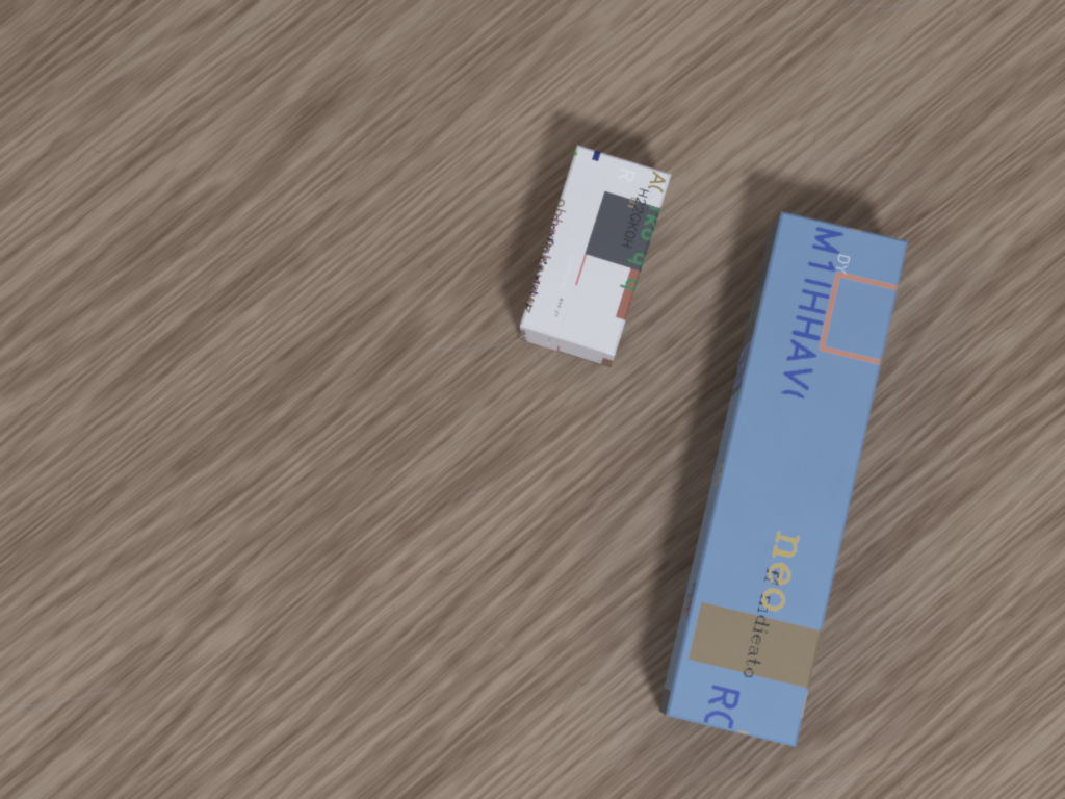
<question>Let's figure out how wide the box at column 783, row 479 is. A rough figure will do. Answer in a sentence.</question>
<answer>That'd be about 5 centimetres.</answer>
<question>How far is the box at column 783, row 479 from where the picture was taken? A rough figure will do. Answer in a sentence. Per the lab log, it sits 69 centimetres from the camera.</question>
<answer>It's 69 centimetres away.</answer>
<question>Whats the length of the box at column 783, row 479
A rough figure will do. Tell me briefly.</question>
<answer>17 centimetres end to end.</answer>
